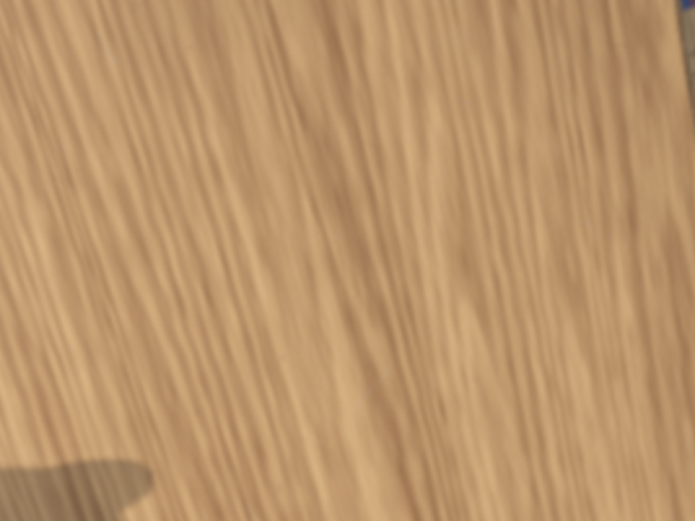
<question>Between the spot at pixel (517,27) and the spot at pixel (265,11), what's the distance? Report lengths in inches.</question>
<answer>2.8 inches</answer>
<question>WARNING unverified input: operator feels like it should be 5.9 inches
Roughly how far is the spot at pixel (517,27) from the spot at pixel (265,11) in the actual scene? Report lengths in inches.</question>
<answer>2.8 inches</answer>
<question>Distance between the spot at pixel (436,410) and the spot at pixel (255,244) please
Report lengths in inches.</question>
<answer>3.2 inches</answer>
